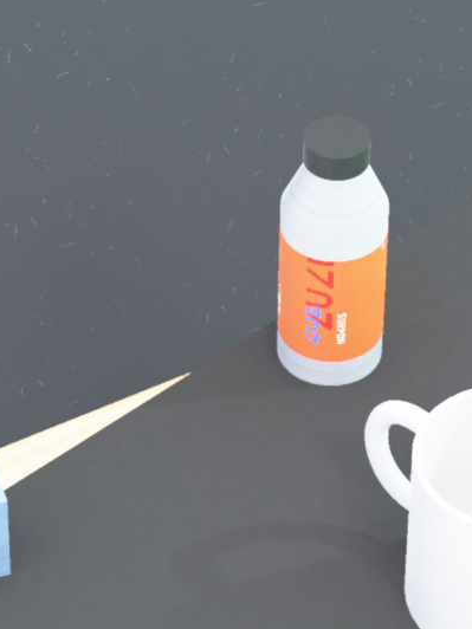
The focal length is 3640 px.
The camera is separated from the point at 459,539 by 5 ft.
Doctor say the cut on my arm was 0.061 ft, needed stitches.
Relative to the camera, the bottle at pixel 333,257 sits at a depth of 5.3 ft.
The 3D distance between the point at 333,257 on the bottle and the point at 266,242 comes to 1.7 ft.
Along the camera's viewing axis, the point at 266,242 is 7 ft out.
